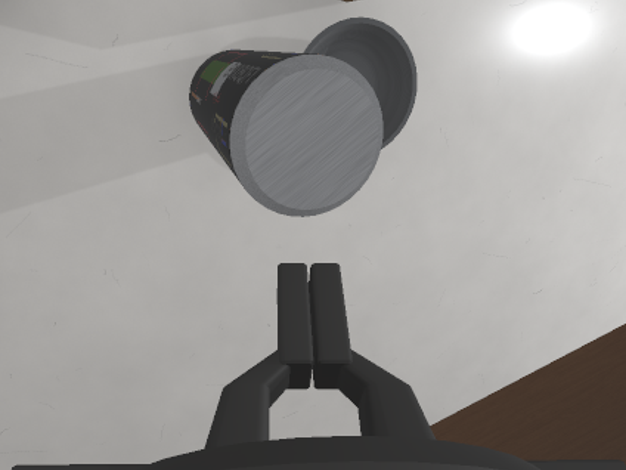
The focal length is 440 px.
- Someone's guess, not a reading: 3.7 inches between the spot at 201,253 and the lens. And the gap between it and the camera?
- I'd say 11.3 inches.
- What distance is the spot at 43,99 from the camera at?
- About 8.7 inches from the camera.
